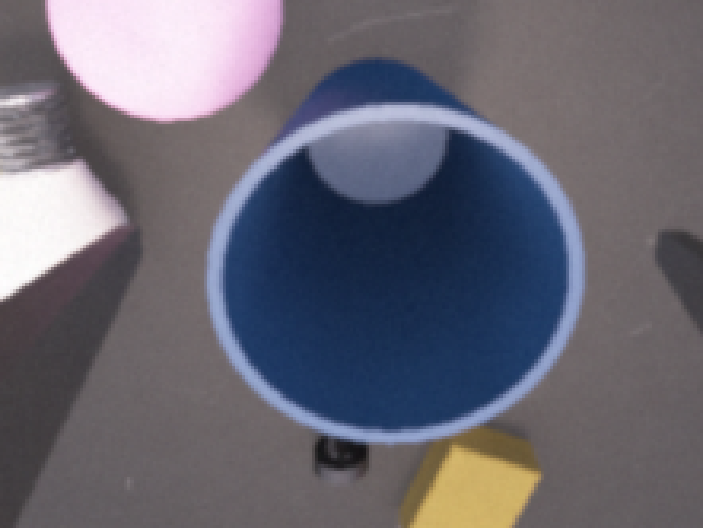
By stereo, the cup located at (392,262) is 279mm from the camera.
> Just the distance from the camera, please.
279mm.
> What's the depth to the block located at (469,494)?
369mm.
